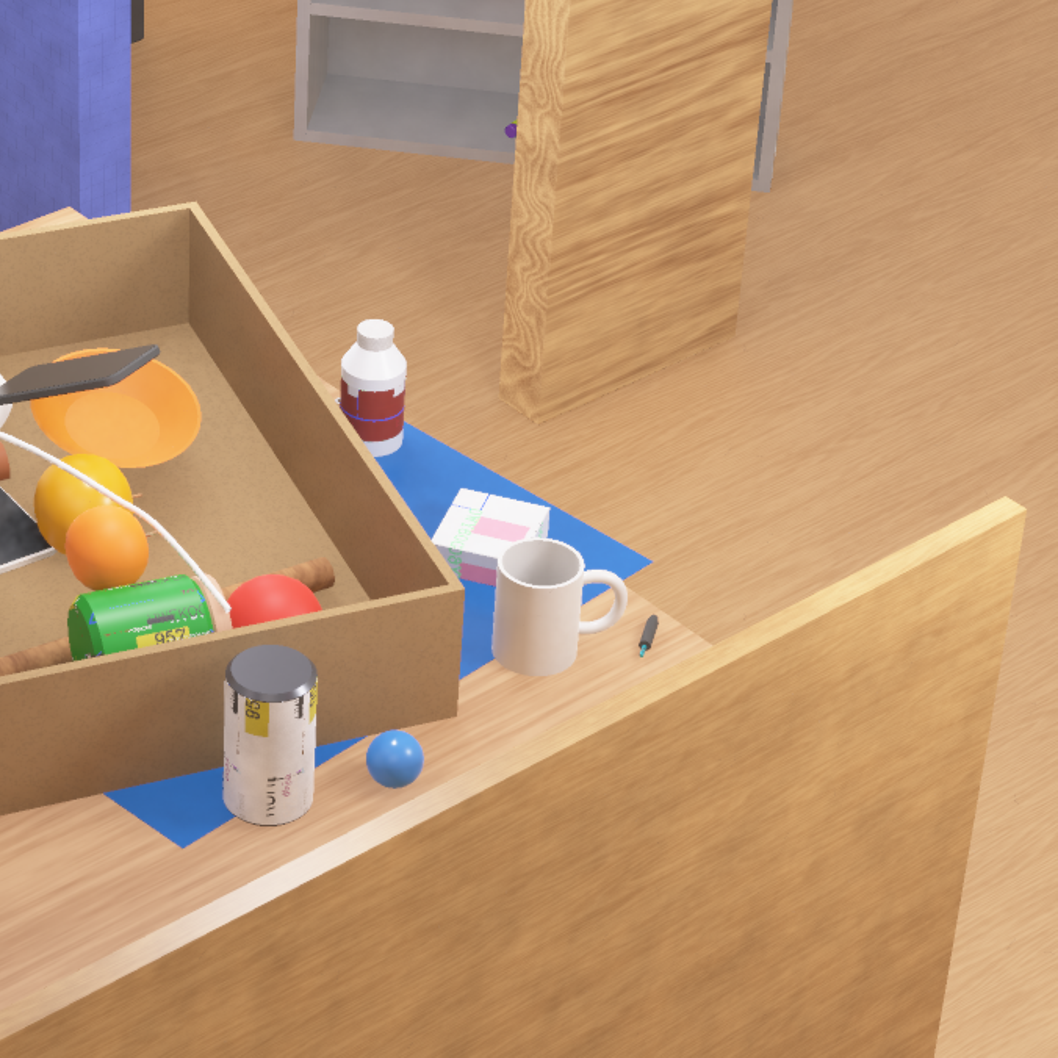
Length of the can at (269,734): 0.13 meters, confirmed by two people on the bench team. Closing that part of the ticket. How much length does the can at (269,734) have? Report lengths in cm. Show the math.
Physical size ≈ 13.0 cm (your figure)
No estimate is needed, so the answer is 13.0 cm.
